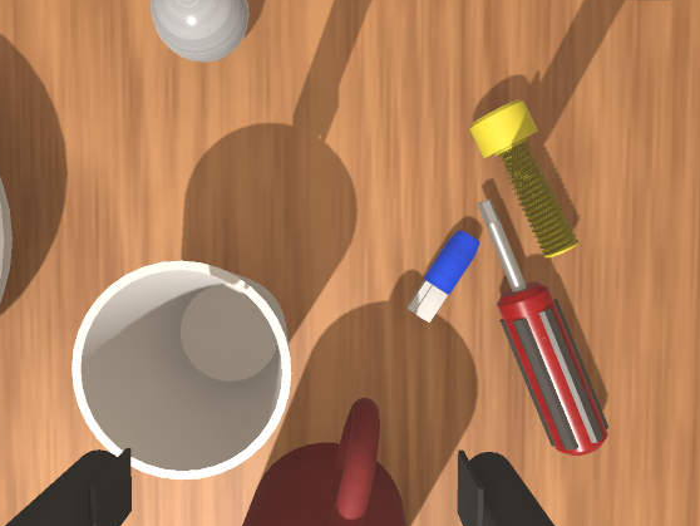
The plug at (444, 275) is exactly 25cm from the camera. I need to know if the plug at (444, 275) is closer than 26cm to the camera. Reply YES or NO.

YES

